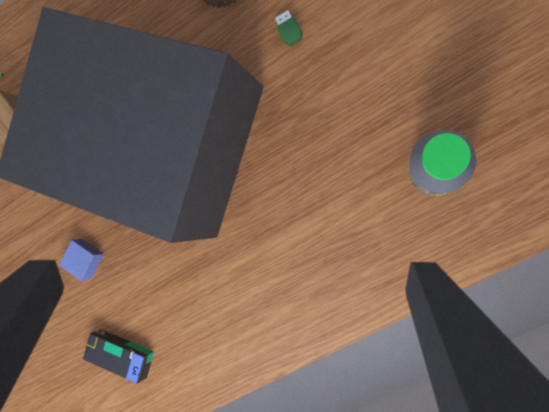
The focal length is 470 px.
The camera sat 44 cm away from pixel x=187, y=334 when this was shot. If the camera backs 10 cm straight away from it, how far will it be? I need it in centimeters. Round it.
54
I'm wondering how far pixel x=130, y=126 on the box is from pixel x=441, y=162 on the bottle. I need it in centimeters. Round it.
22
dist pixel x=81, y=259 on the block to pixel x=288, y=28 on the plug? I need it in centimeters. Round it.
29
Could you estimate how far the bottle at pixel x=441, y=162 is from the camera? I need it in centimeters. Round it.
29
